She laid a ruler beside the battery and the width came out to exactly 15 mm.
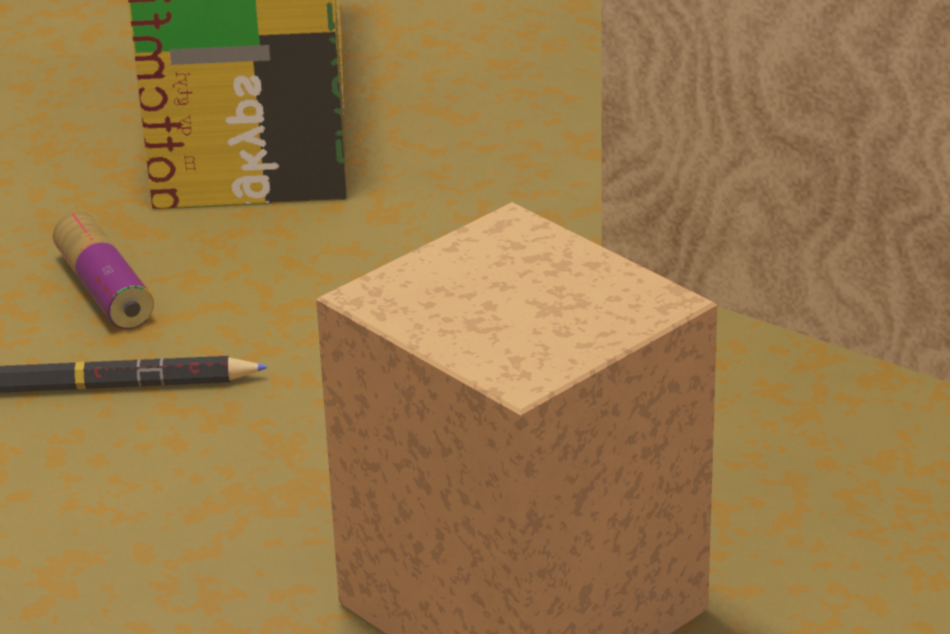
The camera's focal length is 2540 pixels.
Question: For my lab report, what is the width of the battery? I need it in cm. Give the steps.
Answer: Actual span ≈ 1.5 cm (given)
Answer: 1.5 cm
